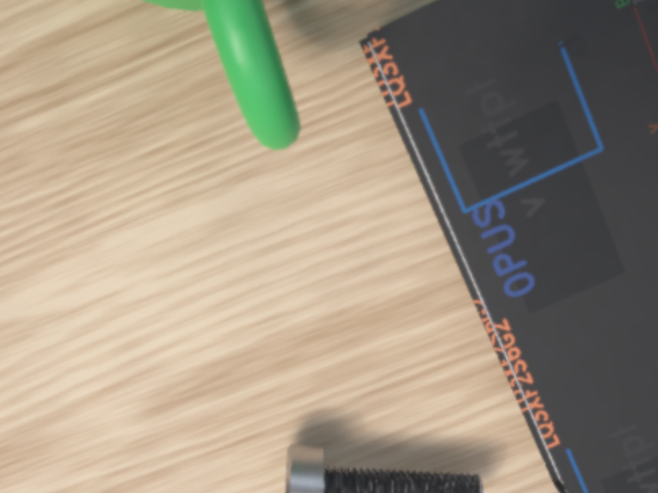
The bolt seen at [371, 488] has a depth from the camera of 21.8 cm.
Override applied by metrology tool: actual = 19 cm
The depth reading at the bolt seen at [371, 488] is 19 cm.
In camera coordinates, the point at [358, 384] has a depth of 20 cm.
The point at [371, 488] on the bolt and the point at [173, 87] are 10.7 cm apart.
